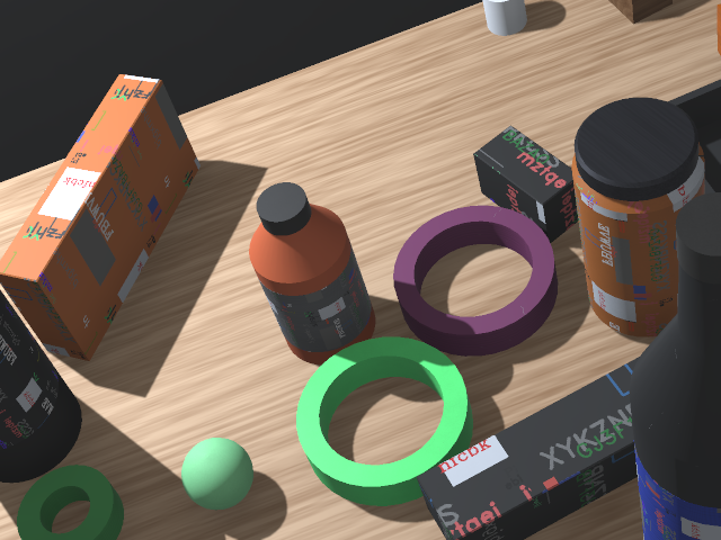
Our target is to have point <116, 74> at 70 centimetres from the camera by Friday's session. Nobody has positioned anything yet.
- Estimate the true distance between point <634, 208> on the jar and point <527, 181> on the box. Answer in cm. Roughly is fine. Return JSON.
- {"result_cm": 15}
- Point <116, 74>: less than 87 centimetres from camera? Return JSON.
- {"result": false}
